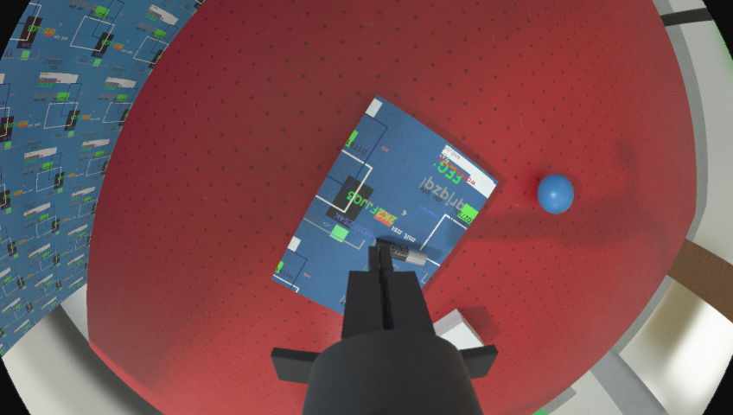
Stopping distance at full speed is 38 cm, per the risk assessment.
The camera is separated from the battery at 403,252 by 21 cm.
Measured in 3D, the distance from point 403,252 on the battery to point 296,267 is 10 cm.
